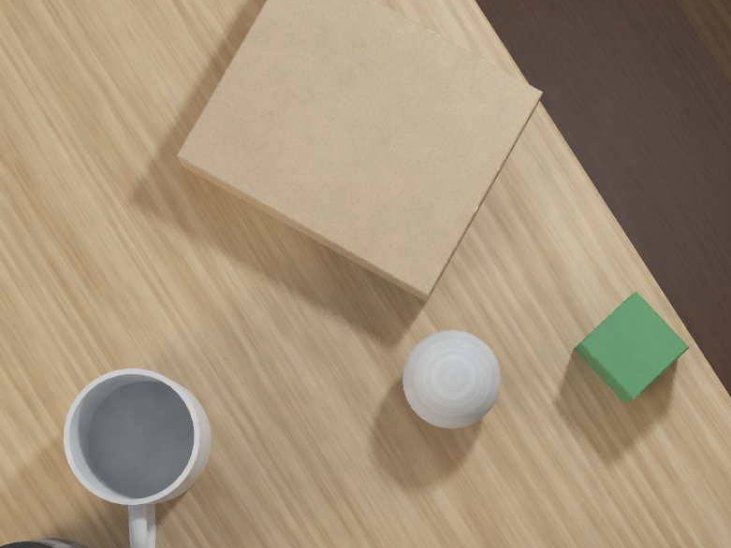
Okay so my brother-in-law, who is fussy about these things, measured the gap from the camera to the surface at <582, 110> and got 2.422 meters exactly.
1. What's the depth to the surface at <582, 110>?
No need to estimate: it's 2.422 meters.
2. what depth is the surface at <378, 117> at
Depth: 1.499 meters.
